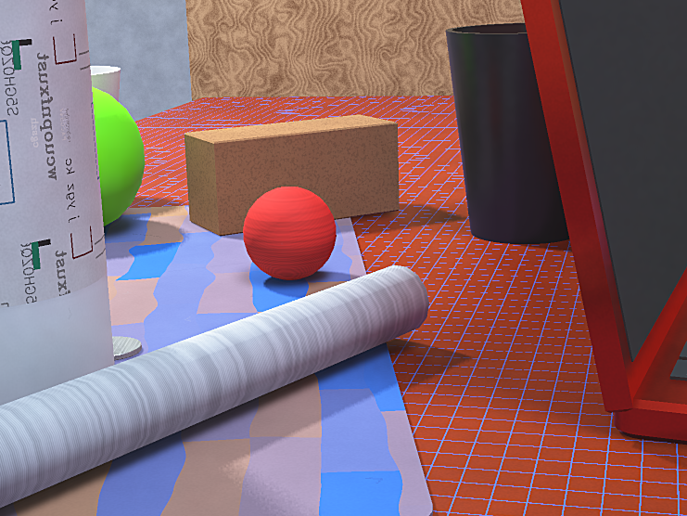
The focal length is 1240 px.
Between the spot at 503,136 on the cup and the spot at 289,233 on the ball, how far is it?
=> 12.5cm
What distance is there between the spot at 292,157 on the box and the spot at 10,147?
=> 28.8cm
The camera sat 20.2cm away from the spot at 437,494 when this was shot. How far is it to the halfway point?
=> 10.1cm
